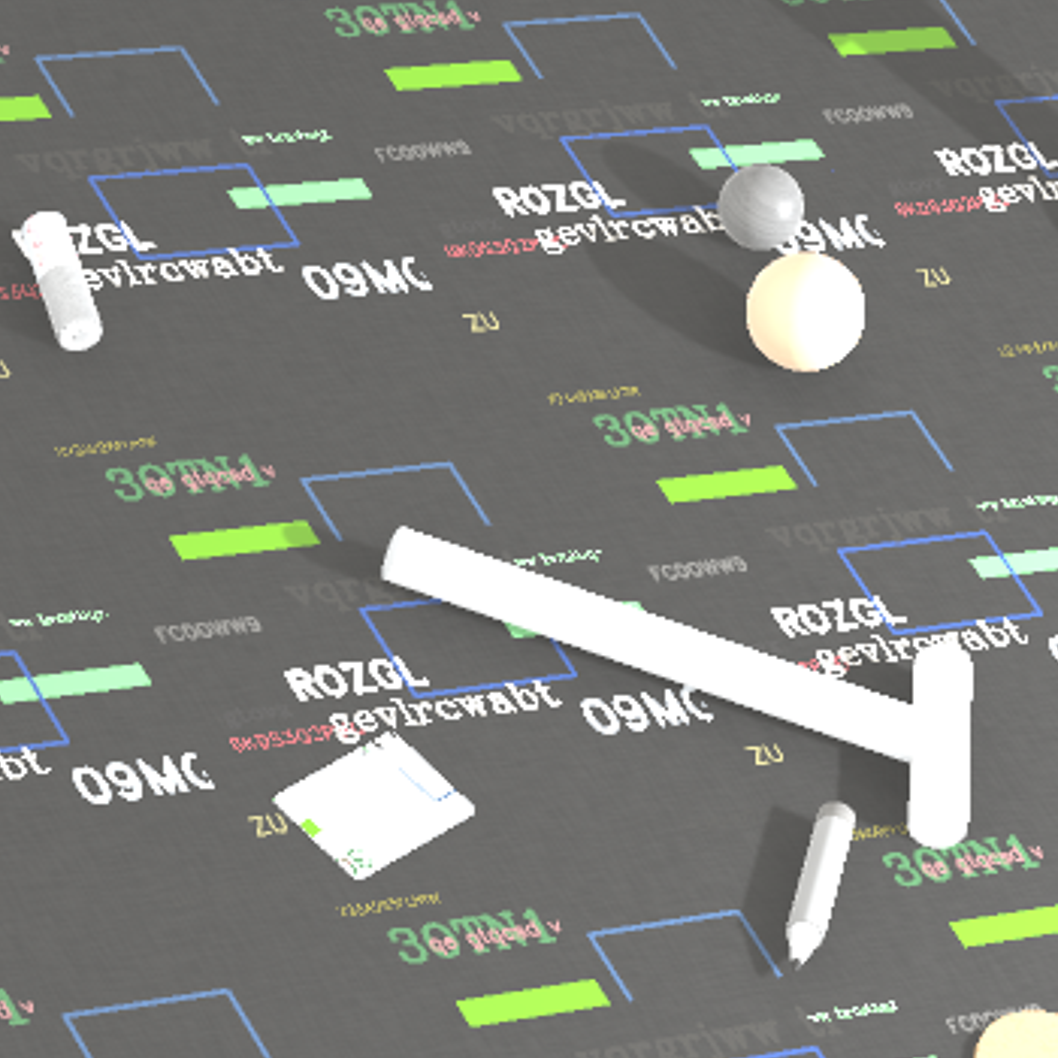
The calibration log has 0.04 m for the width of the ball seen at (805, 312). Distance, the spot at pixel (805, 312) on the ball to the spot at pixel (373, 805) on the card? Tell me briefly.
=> Straight line: 0.31 m.
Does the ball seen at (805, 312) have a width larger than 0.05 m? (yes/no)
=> no
